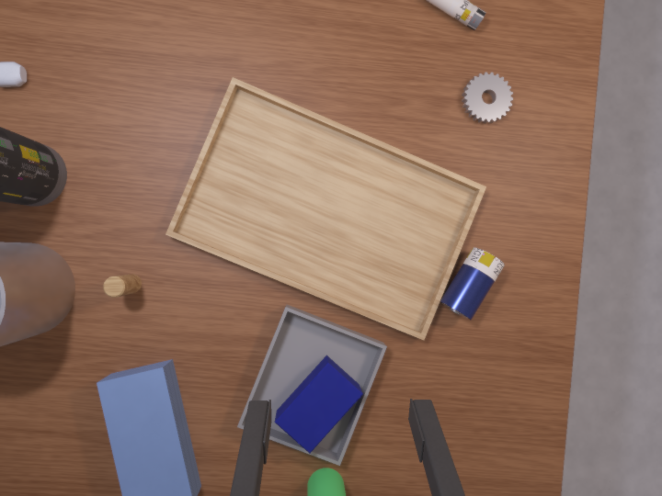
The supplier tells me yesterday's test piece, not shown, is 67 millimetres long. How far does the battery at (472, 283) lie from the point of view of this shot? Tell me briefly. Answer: Depth: 417 millimetres.
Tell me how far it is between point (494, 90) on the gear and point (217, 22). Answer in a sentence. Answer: My estimate is 274 millimetres.
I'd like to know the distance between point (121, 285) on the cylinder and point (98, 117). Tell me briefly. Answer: Looks like 165 millimetres.
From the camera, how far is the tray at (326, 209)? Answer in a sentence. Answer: It's 439 millimetres away.
